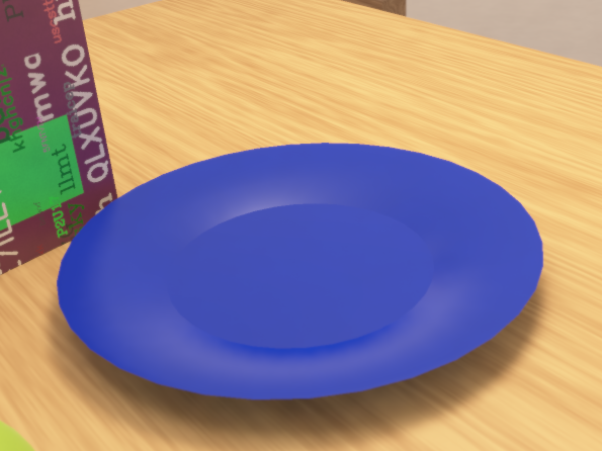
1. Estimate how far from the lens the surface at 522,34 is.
roughly 3010mm
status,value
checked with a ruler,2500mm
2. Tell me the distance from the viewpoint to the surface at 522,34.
2500mm
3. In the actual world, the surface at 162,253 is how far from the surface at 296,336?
roughly 71mm
